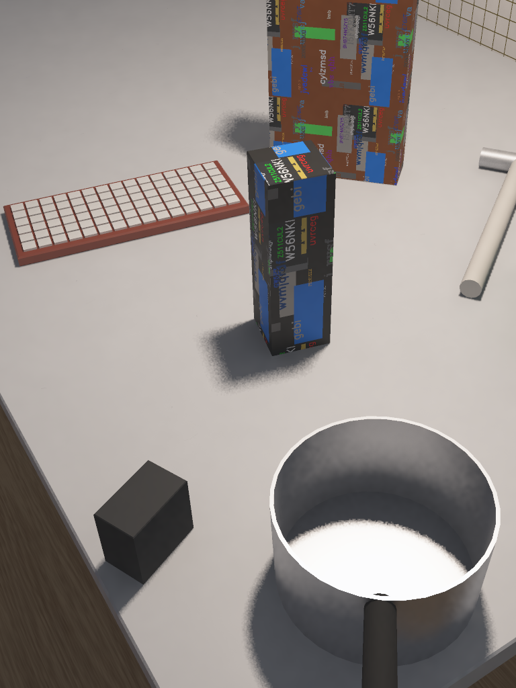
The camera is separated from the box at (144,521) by 65 centimetres.
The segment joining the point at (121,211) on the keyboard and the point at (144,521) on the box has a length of 54 centimetres.
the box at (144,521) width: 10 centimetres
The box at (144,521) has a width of 10 centimetres.
